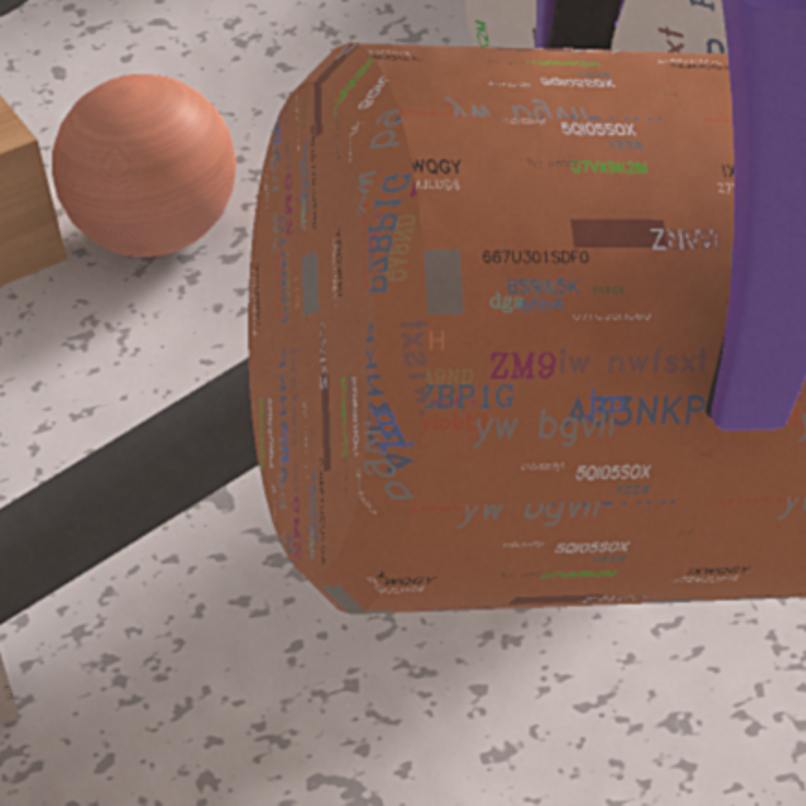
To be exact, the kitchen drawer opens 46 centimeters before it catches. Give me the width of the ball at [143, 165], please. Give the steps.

Distance from the camera ≈ 90.9 cm
Edges: (52, 165), (235, 165)
Apparent size = 235 − 52 = 183 px
Focal length ≈ 2970 px
Physical size = distance from the camera × apparent size ÷ focal length = 90.9 × 183 ÷ 2970 = 5.6 cm
